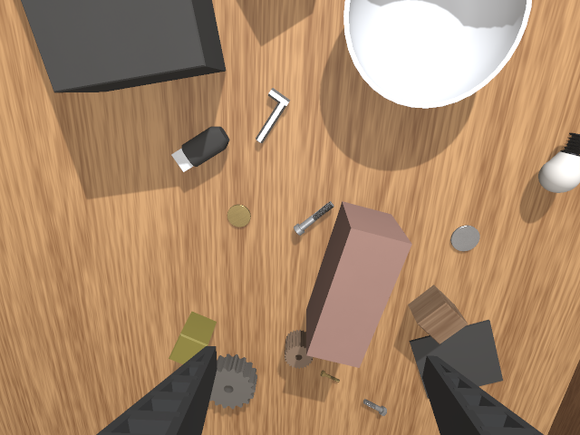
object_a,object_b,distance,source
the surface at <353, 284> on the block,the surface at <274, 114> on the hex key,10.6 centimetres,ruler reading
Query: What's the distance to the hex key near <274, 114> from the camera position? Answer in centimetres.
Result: 20 centimetres
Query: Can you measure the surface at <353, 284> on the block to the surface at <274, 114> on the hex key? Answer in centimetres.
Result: 10.6 centimetres
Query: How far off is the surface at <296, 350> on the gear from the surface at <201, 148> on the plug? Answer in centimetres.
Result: 15 centimetres
